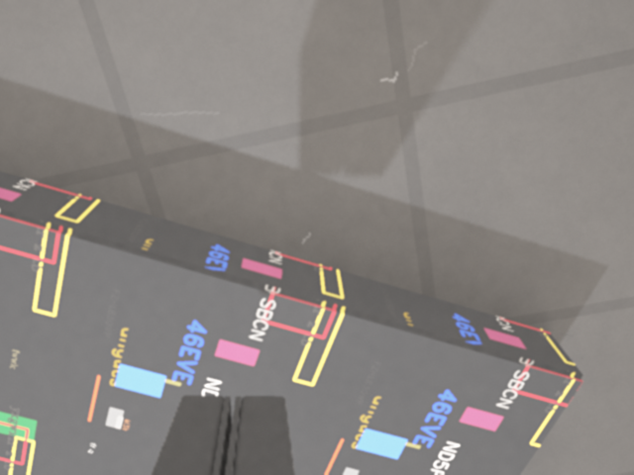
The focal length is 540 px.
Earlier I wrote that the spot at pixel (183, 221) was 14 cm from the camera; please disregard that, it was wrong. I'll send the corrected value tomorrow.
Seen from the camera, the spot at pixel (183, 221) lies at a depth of 12 cm.
